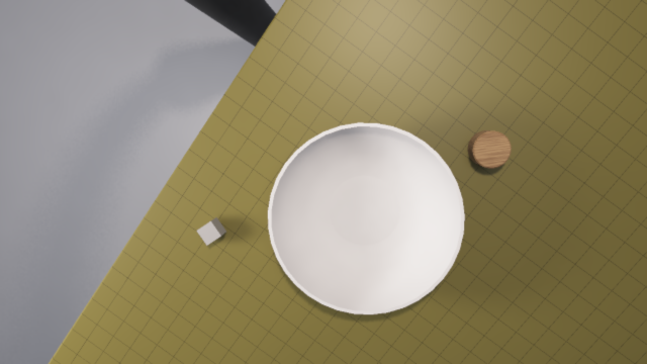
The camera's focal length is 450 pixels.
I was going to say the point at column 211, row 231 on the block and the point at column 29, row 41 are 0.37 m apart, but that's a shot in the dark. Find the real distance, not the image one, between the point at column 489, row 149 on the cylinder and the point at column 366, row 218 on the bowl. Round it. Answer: Measured in 3D, the distance from the point at column 489, row 149 on the cylinder to the point at column 366, row 218 on the bowl is 0.13 m.
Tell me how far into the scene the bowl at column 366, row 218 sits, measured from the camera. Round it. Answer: Measured from the camera, the bowl at column 366, row 218 is 0.45 m away.
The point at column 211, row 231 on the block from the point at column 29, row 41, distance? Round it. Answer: In the real scene, the point at column 211, row 231 on the block and the point at column 29, row 41 are separated by 1.37 m, point to point.
